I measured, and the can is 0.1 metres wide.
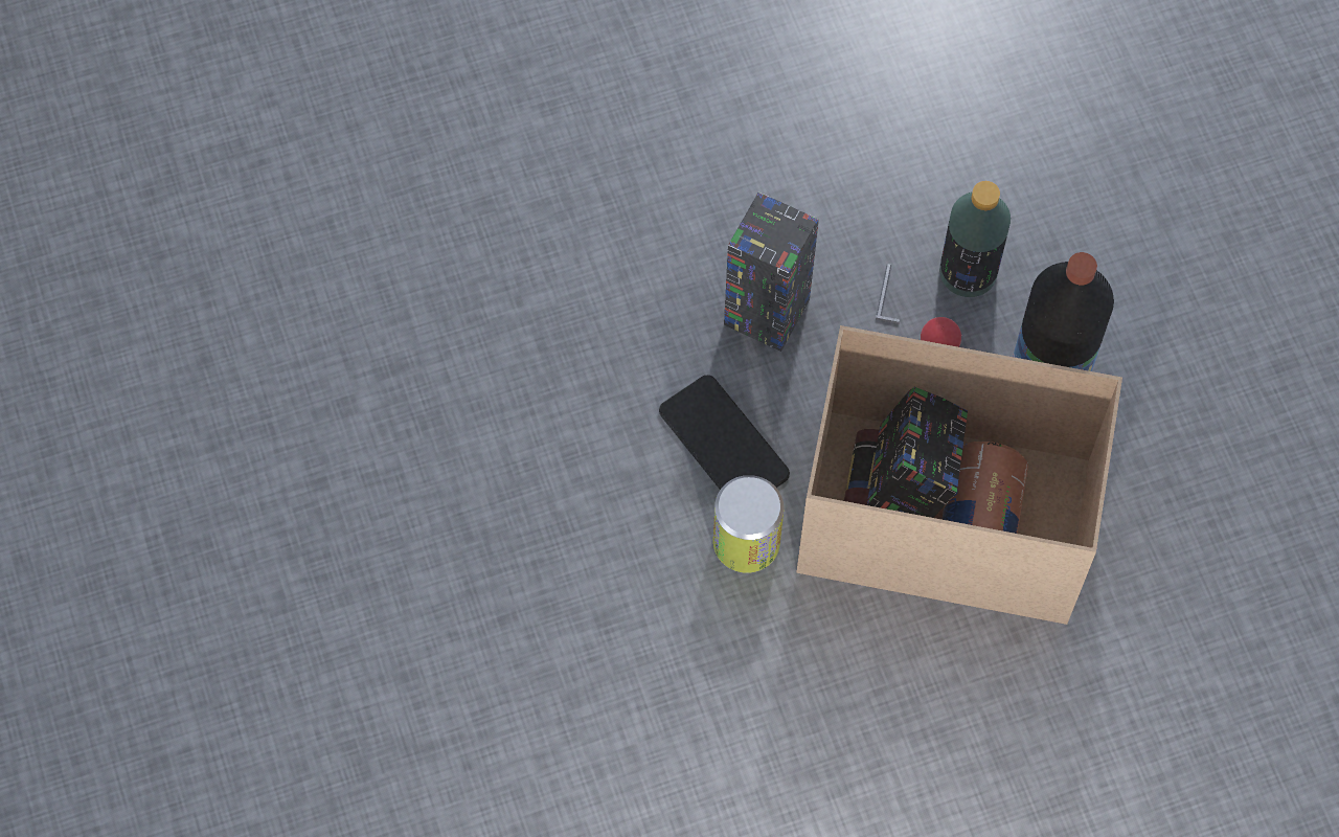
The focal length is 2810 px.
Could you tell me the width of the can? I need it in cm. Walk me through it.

True size ≈ 10.0 cm (as stated)
Answer: 10.0 cm
